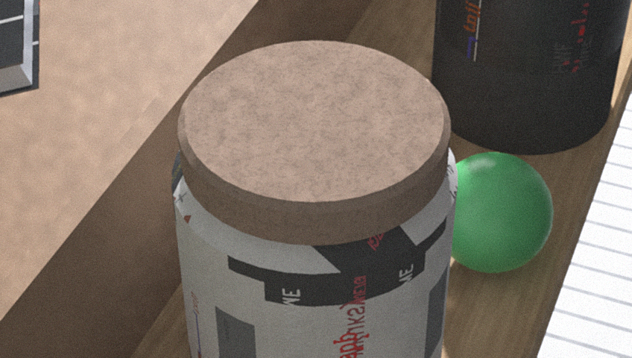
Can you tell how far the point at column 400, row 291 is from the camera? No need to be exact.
32 cm.

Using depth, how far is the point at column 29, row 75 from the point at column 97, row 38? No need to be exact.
17 cm.

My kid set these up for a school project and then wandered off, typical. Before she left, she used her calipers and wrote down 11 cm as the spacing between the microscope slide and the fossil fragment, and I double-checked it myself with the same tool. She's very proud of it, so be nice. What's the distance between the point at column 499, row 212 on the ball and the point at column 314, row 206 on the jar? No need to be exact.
13 cm.

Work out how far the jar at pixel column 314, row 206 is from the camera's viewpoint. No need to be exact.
30 cm.

